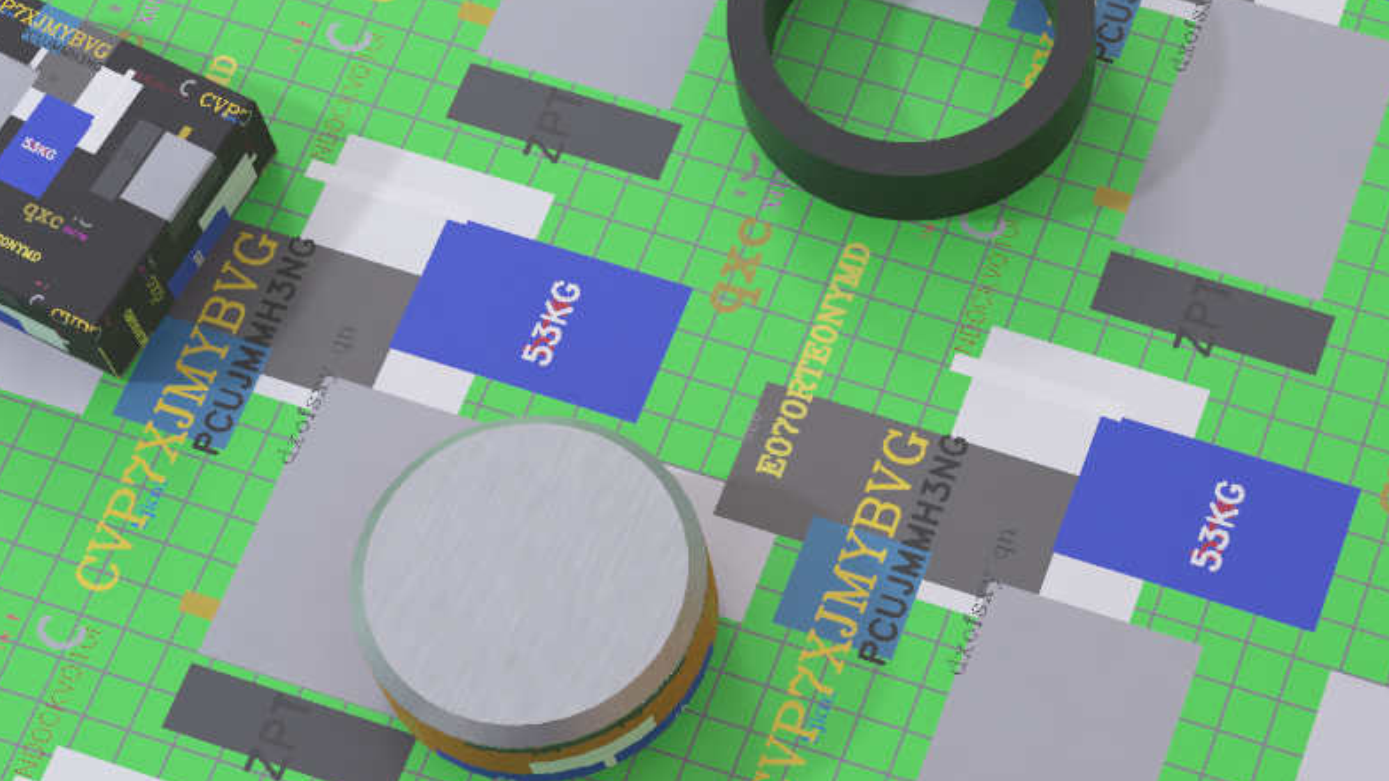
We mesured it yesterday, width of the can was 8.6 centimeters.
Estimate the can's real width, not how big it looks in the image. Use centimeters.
8.6
